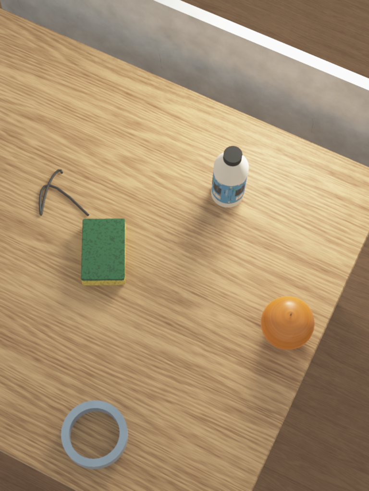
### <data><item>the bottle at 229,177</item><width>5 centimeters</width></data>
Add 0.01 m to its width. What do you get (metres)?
That would be 0.06 m.

